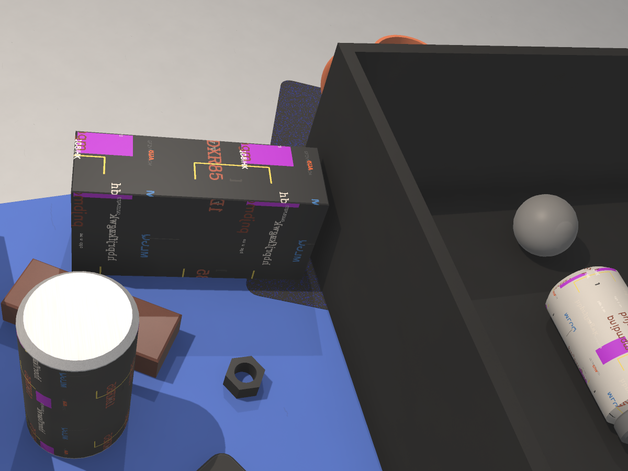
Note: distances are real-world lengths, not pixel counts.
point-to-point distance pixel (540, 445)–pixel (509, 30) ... 1800 millimetres
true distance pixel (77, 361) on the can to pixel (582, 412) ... 402 millimetres
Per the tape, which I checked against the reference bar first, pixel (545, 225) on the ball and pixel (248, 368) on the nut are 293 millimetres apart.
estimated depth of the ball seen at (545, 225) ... 669 millimetres
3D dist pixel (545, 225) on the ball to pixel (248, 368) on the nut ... 293 millimetres
